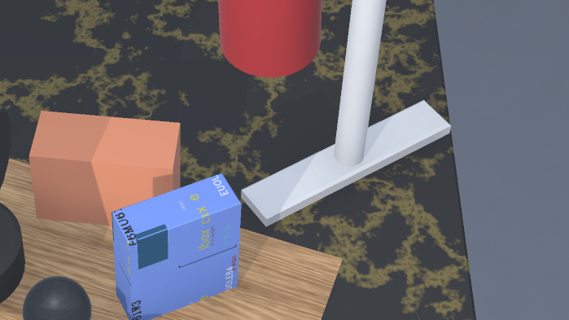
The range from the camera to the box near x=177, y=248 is 78 cm.
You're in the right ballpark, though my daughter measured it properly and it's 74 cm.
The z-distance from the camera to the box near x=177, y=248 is 74 cm.
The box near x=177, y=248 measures 8 cm across.
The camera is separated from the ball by 74 cm.
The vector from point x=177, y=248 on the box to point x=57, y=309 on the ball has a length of 8 cm.
